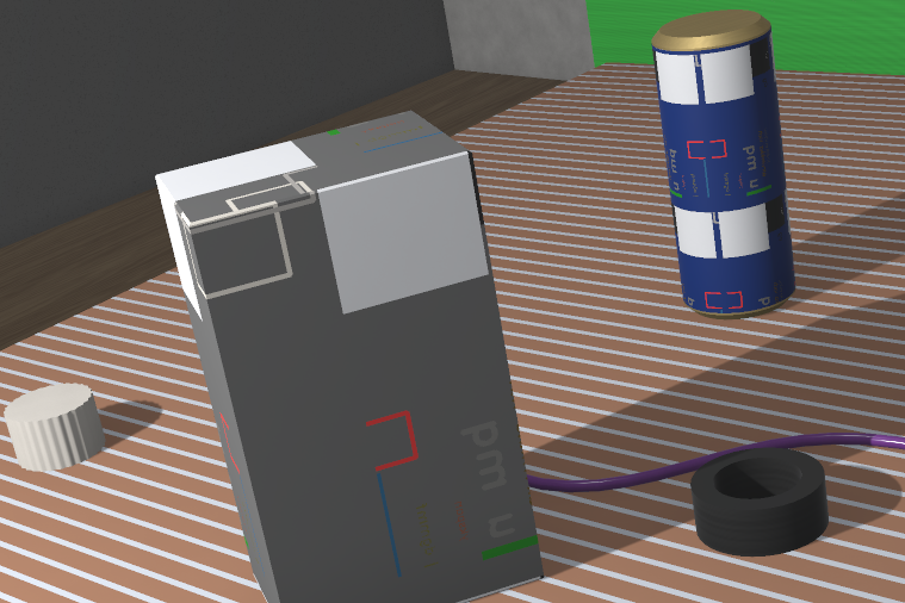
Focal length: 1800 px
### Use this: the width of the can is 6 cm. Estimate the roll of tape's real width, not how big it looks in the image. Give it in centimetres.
about 5 cm

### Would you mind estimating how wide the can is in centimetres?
6 cm

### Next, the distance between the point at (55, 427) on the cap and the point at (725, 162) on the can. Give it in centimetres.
about 37 cm

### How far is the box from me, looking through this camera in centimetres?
about 70 cm

